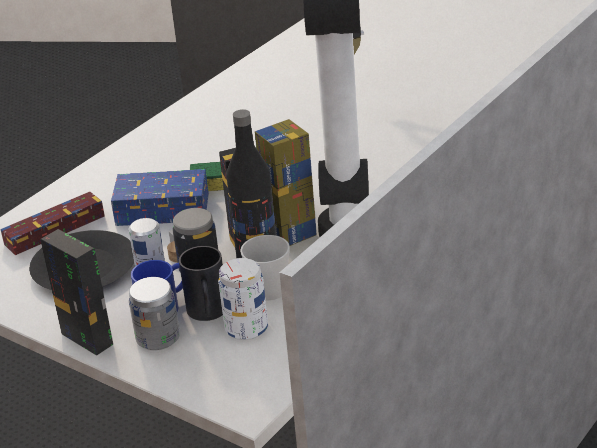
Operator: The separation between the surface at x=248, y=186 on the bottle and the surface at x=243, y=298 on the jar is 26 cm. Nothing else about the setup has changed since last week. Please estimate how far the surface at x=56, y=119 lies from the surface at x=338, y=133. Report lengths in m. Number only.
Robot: 2.87
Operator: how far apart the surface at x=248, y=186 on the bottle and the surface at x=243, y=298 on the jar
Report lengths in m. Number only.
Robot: 0.26
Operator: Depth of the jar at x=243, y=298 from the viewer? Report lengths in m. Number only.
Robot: 2.44
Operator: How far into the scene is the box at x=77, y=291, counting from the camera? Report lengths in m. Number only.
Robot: 2.42
